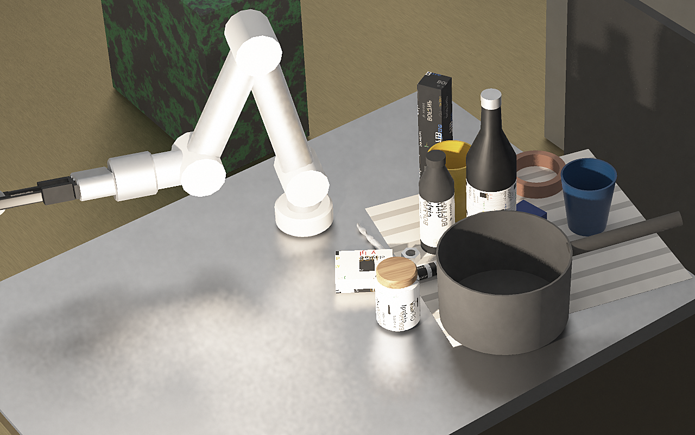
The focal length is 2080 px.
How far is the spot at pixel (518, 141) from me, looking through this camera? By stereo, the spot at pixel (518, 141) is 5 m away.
5 m.
